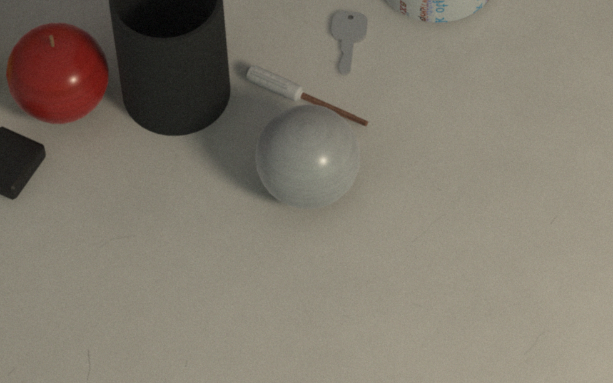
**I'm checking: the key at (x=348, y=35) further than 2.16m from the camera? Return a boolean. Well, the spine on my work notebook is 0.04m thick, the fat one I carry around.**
False

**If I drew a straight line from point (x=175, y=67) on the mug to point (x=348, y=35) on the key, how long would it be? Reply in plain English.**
A string stretched from point (x=175, y=67) on the mug to point (x=348, y=35) on the key would measure 0.16m.

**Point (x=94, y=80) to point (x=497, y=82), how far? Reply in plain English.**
Going straight from point (x=94, y=80) to point (x=497, y=82) covers 0.28m.

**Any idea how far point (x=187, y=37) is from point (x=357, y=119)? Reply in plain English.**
The Euclidean distance from point (x=187, y=37) to point (x=357, y=119) measures 0.15m.

